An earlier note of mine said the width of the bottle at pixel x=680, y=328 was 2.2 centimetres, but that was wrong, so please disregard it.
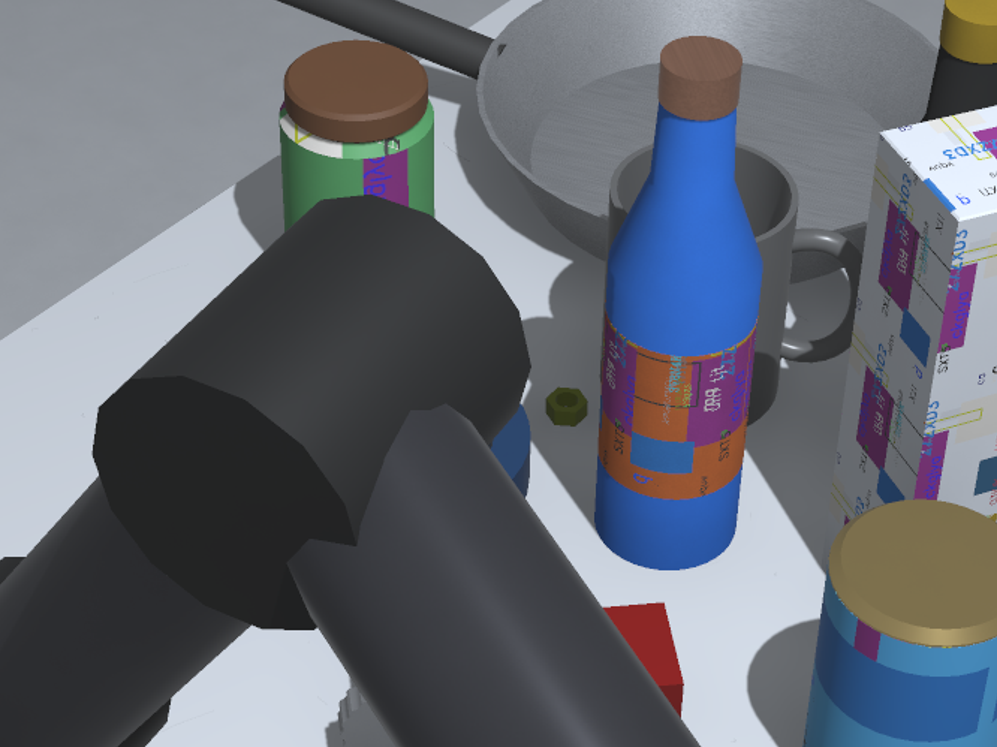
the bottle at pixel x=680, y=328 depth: 97.5 centimetres
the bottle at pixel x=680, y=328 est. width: 5.8 centimetres
